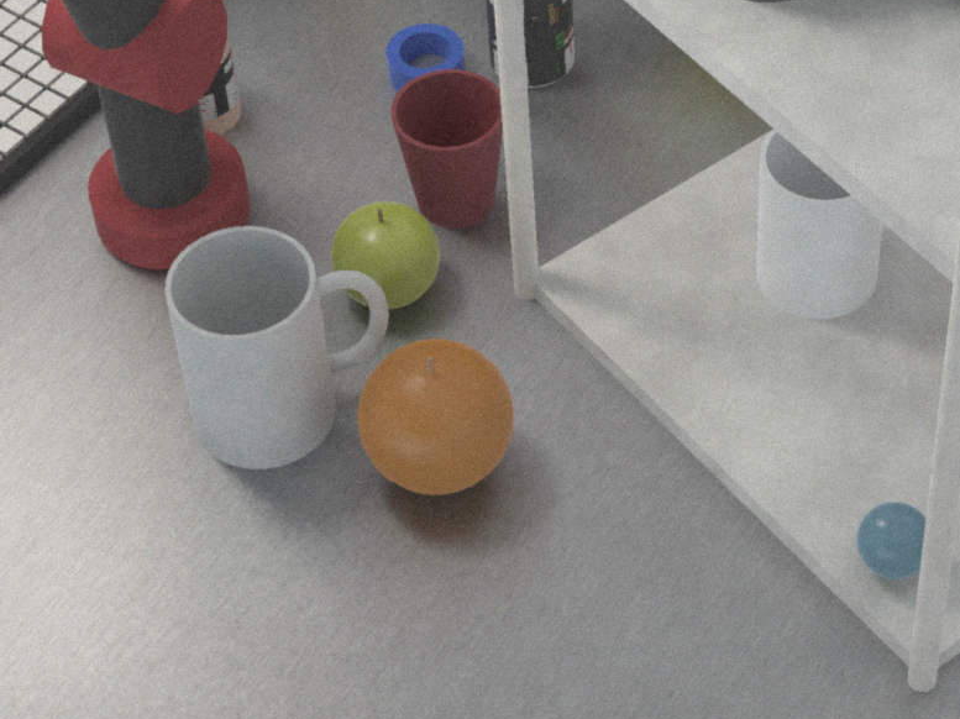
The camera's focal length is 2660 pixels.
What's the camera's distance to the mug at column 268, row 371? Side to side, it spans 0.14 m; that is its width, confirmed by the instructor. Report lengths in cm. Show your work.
Actual size = 14.0 cm (your figure)
Edges: (168, 304), (332, 387)
Size in the image = sqrt((332 - 168)**2 + (387 - 304)**2) = 184 px
Distance from the camera = focal length * actual size / size in the image = 2660 * 14.0 / 184 = 202.4 cm
